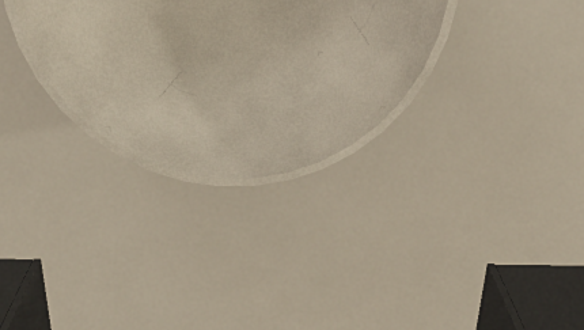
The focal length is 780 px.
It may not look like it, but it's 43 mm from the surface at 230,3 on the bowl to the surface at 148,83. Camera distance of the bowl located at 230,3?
Approx. 295 mm.
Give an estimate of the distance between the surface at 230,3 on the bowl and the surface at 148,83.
43 mm.
